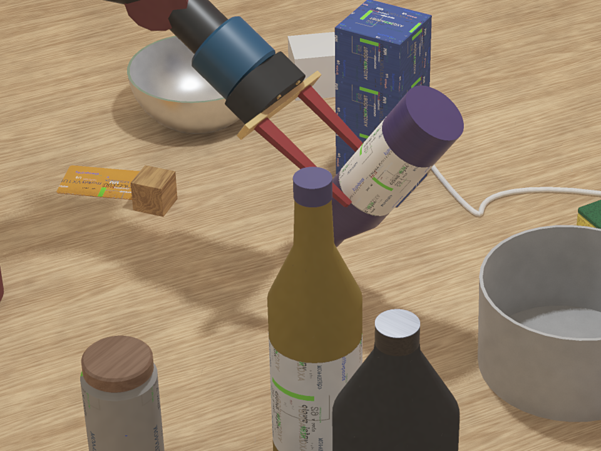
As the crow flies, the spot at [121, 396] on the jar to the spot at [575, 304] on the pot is 0.489 metres.
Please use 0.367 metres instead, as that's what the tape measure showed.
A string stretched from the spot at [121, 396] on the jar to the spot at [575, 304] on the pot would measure 0.367 metres.
